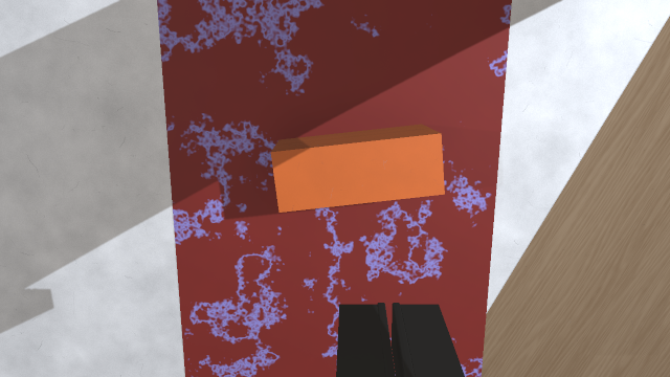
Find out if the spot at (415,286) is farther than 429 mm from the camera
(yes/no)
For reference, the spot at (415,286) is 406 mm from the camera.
No

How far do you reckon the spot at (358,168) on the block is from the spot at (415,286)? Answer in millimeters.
A straight line from the spot at (358,168) on the block to the spot at (415,286) would be 140 mm long.

